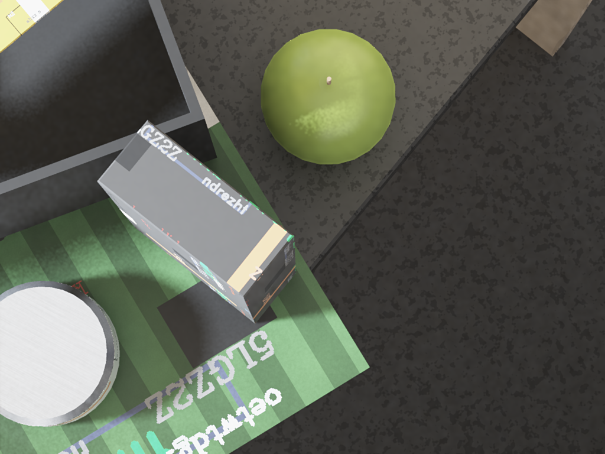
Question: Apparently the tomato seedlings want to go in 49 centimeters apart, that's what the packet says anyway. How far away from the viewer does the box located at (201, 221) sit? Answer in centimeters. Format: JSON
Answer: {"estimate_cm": 77.2}

